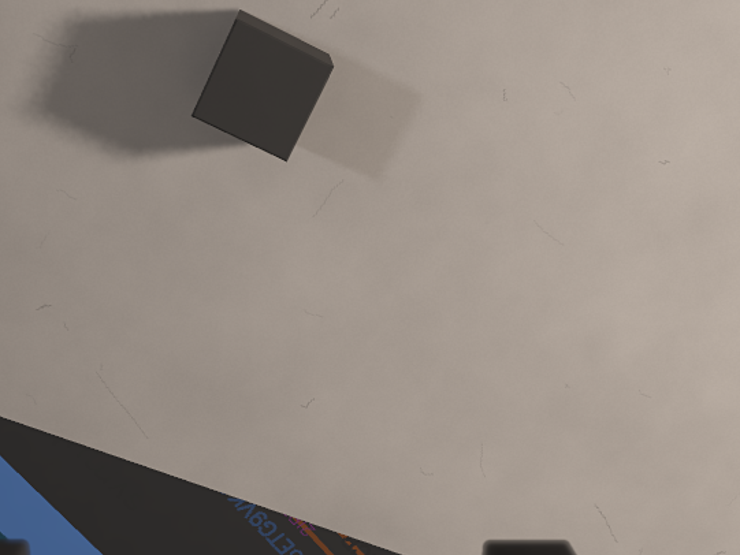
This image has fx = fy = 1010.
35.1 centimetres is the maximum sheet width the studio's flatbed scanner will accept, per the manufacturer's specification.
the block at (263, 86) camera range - 32.6 centimetres
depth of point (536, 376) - 40.9 centimetres
